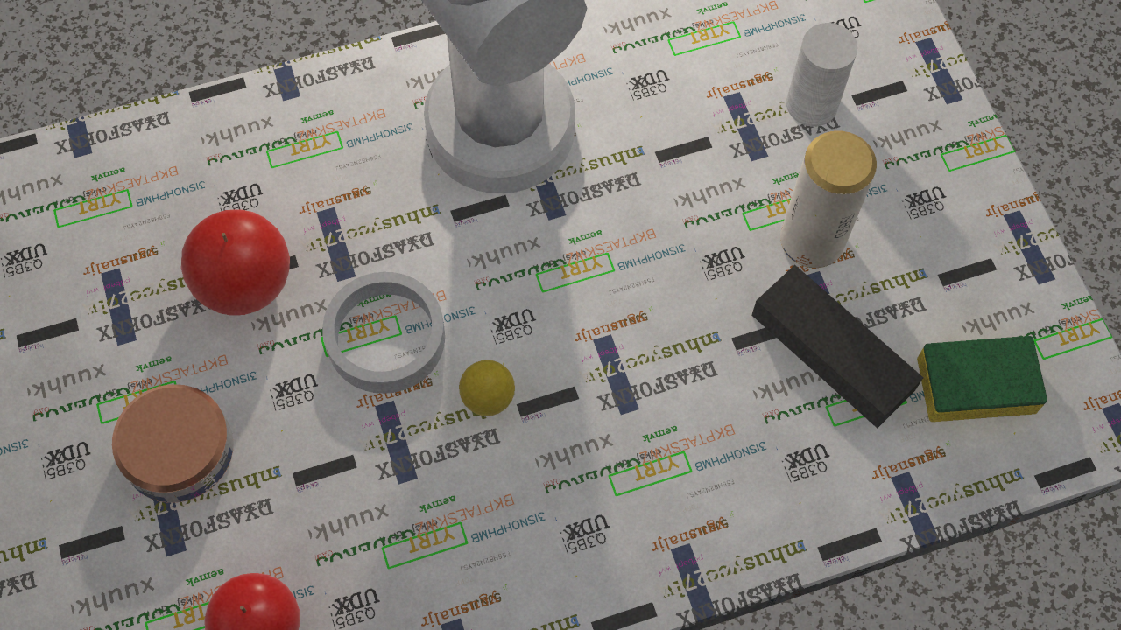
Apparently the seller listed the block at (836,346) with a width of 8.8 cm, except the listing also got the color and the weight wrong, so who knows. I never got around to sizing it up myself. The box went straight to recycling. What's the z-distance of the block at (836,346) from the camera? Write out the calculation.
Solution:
Real span ≈ 5.2 cm
Edges: (812, 370), (858, 320)
Span in the image = √((858 − 812)² + (370 − 320)²) = 68 px
Focal length ≈ 1490 px
Distance from the camera = focal length × real span / span in the image = 1490 × 5.2 / 68 = 113.9 cm
